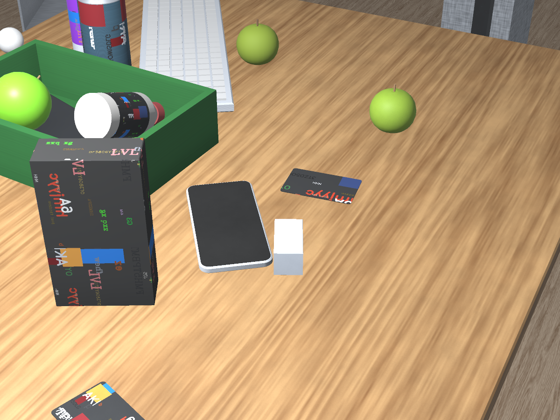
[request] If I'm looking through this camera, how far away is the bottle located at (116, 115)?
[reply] 39.2 inches.
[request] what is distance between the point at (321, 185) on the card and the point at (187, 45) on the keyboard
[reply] 16.3 inches.
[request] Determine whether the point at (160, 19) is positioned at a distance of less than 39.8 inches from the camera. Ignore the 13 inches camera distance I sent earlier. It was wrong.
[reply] Nope.
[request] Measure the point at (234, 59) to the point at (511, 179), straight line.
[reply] 19.1 inches.
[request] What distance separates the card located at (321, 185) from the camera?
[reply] 40.7 inches.
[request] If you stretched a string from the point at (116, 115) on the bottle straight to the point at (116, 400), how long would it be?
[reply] 14.5 inches.
